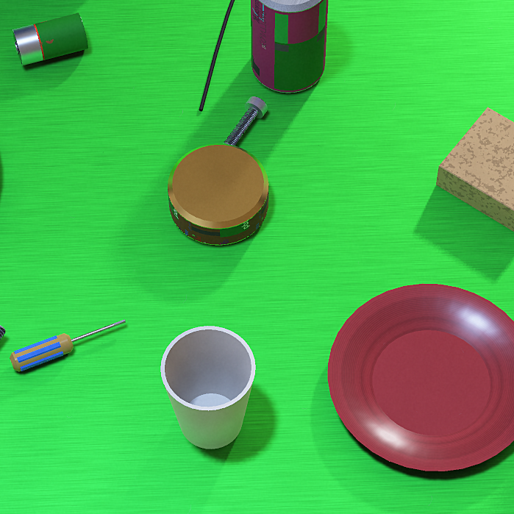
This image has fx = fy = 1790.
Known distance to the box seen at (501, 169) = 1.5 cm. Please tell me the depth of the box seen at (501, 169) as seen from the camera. 1.5 cm can't be right. It looks like about 1.51m.
